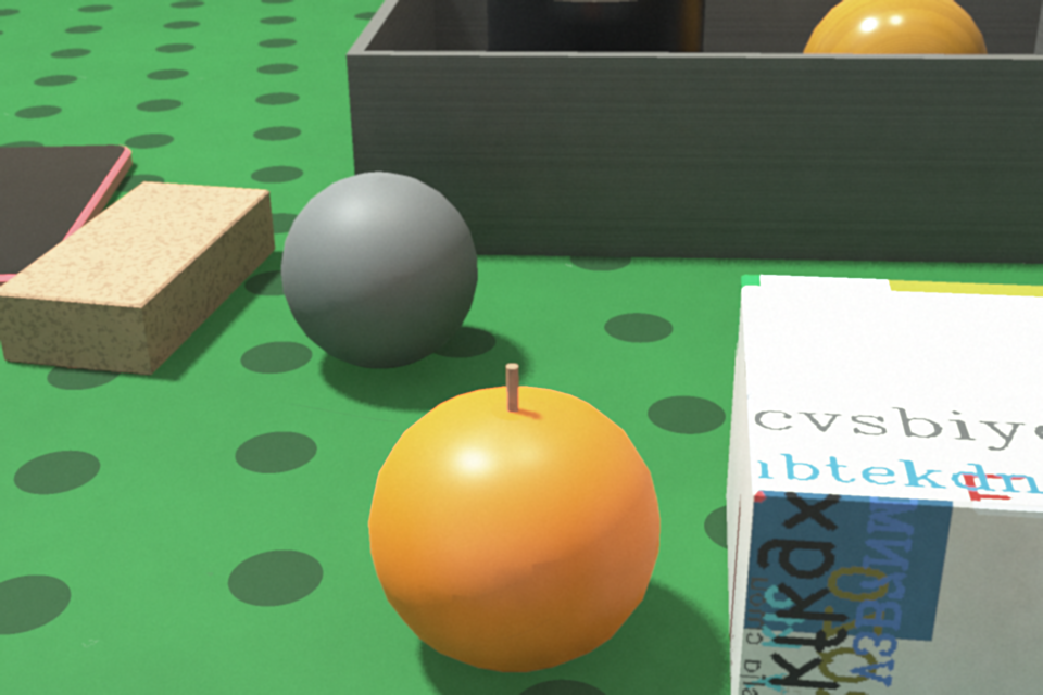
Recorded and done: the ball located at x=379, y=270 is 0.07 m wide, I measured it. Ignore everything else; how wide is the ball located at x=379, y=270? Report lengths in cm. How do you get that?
Physical size: about 7.0 cm, as given
Answer: 7.0 cm
